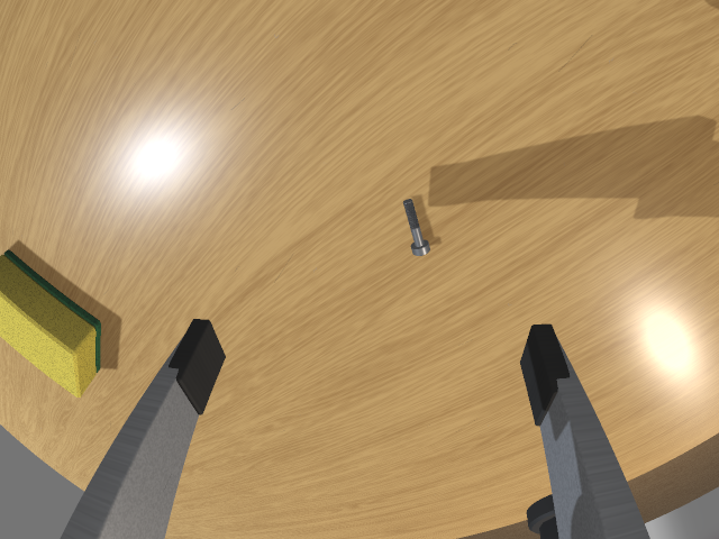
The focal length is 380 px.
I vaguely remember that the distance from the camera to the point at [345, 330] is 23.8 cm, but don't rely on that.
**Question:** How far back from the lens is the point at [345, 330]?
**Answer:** 19.3 cm

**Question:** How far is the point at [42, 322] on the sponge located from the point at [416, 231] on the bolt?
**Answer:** 24.2 cm

